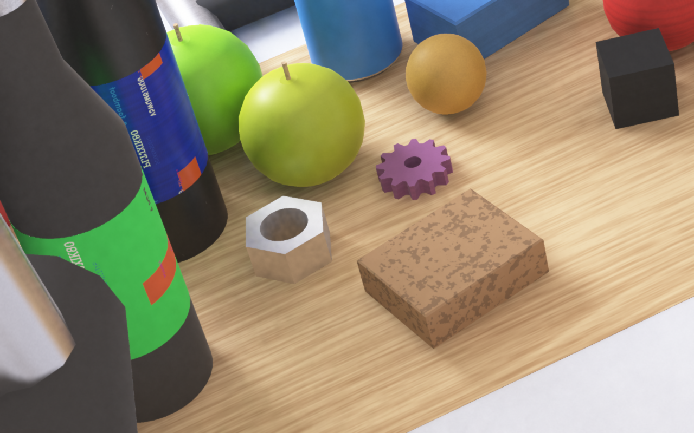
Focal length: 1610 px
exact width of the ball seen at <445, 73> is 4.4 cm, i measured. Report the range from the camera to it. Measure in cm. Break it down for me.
Physical span ≈ 4.4 cm (from the question)
Opposite edges: (417, 45), (474, 101)
Apparent span = sqrt((474 - 417)^2 + (101 - 45)^2) = 80 px
Depth = focal length * physical span / apparent span = 1610 * 4.4 / 80 = 88.6 cm
